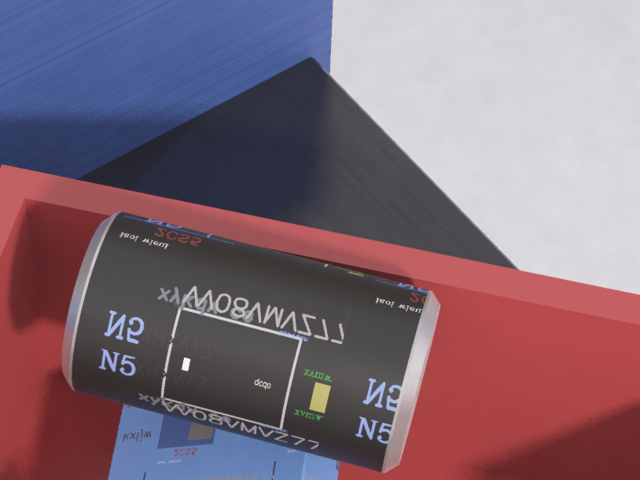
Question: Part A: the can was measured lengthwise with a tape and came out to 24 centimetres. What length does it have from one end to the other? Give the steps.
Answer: Real size ≈ 24.0 cm (from the question)
There's nothing to calculate: the length is 24.0 cm.
